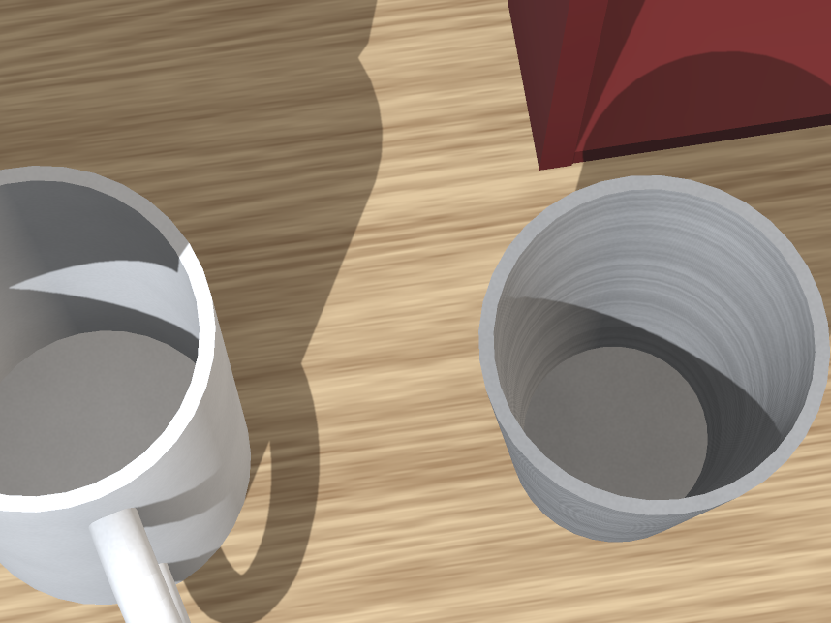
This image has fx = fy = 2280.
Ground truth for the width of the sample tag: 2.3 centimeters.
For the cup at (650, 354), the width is 7 centimeters.
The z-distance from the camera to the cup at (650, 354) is 54.1 centimeters.
